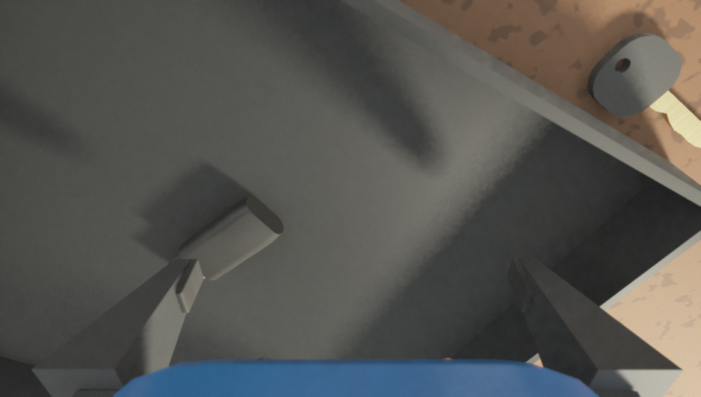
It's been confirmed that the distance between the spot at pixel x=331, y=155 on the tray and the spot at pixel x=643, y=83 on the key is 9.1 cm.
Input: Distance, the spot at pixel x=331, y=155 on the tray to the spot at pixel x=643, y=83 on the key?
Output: 9.1 cm.
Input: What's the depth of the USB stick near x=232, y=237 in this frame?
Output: ~13.4 cm.
